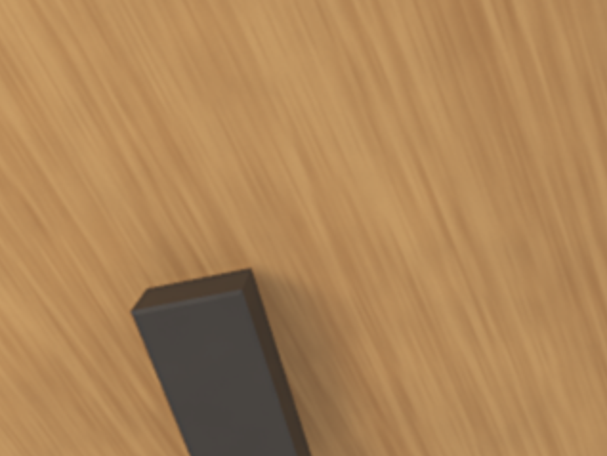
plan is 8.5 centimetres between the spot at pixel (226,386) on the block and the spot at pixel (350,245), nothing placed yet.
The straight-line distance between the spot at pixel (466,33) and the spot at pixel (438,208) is 6.8 centimetres.
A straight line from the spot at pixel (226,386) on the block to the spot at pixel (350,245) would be 8 centimetres long.
